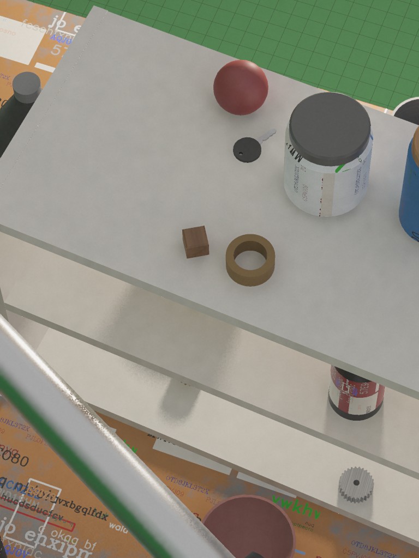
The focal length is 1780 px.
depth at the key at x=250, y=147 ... 1.77 meters
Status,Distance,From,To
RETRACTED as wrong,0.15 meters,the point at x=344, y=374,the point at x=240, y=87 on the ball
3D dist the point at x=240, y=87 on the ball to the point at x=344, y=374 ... 0.3 meters
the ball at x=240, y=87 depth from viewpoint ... 1.75 meters
